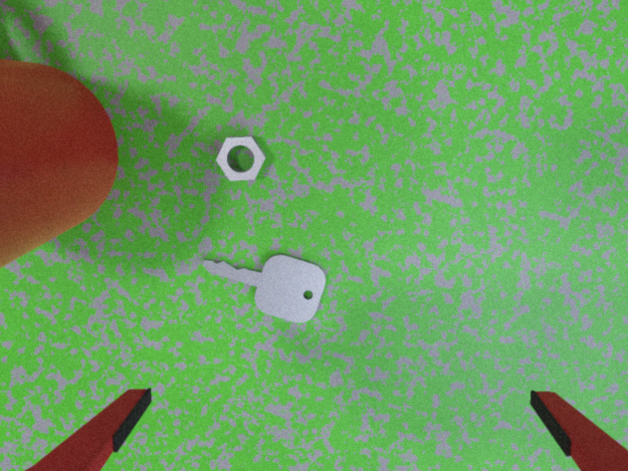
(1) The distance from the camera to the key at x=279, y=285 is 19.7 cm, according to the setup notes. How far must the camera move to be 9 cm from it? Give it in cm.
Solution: 10.7 cm
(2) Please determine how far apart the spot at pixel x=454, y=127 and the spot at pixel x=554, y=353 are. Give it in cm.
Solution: around 8.3 cm
